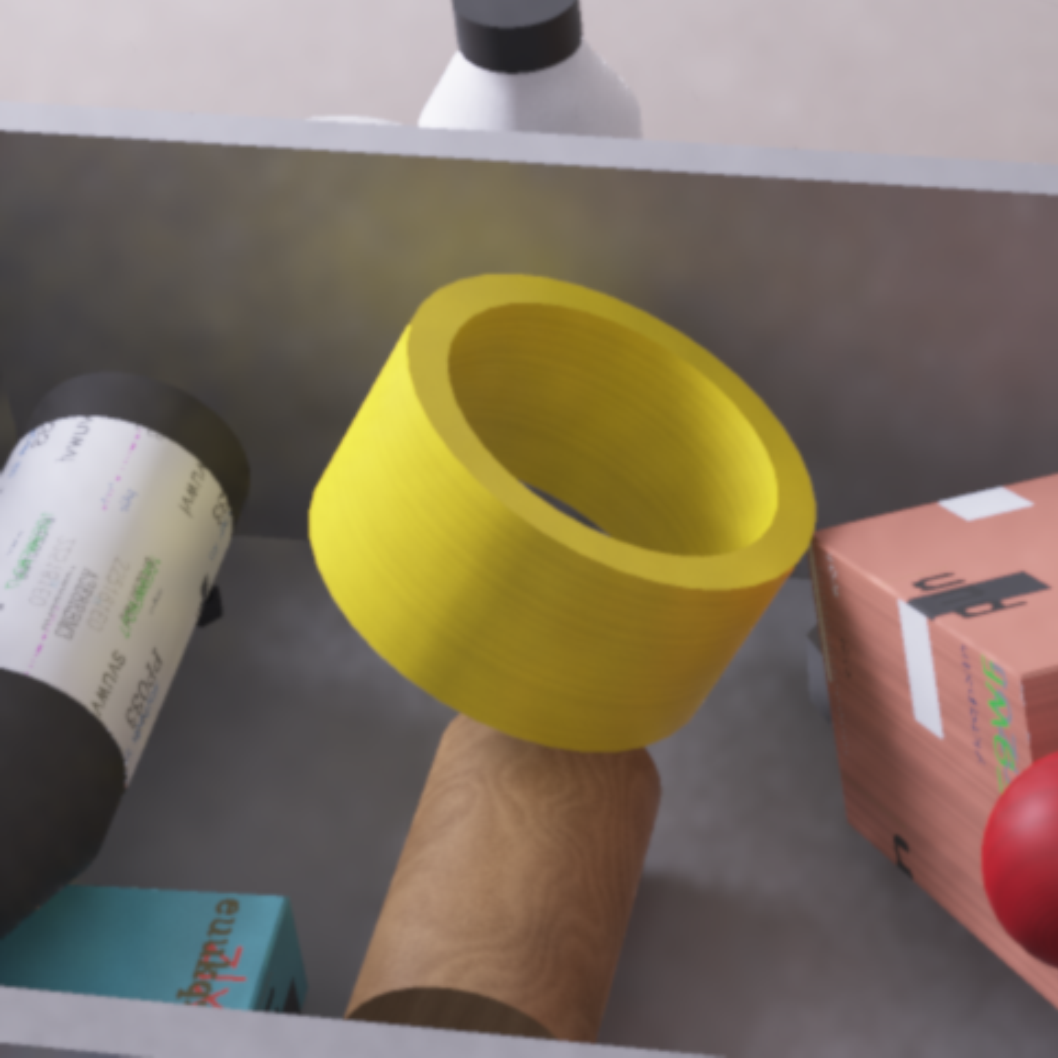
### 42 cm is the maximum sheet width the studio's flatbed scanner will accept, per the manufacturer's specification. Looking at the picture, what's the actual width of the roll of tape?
roughly 9.1 cm

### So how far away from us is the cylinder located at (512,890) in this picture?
roughly 62.9 cm

